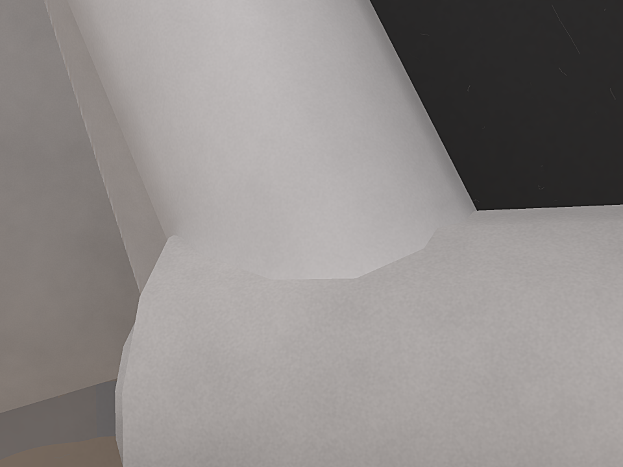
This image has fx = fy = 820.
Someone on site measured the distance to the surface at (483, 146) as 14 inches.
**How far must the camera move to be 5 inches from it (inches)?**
Going by the figure you gave, it's 9 inches.

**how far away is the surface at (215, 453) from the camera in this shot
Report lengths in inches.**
The camera is 5 inches from the surface at (215, 453).

